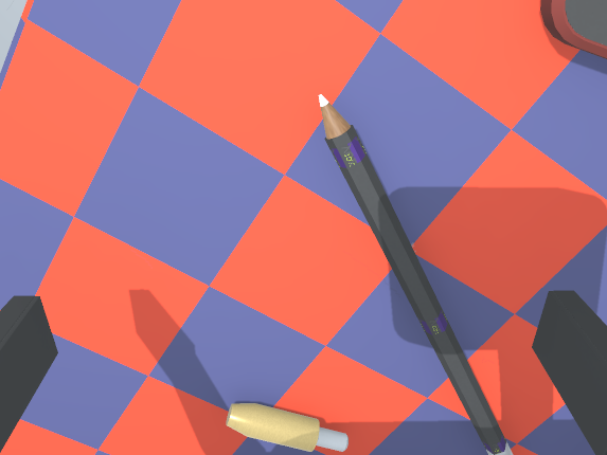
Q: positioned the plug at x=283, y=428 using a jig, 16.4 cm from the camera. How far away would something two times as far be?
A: 32.8 cm
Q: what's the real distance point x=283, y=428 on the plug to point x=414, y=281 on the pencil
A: about 6.8 cm
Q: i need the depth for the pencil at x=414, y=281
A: about 14 cm
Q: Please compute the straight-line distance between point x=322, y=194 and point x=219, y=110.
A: about 3.5 cm
